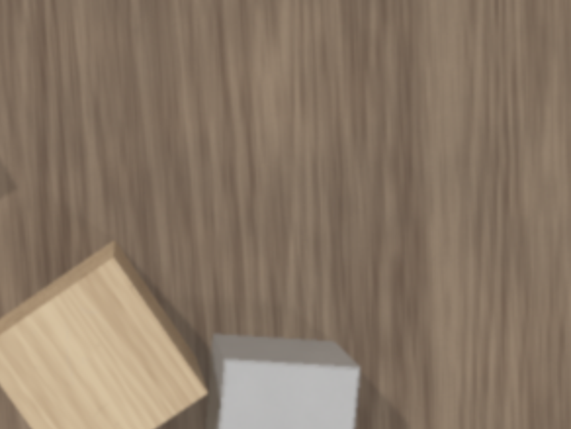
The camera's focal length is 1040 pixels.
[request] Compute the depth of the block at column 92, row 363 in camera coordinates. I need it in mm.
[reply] approximately 346 millimeters
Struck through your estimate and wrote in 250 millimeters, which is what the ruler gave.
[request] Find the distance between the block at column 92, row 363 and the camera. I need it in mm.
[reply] 250 millimeters
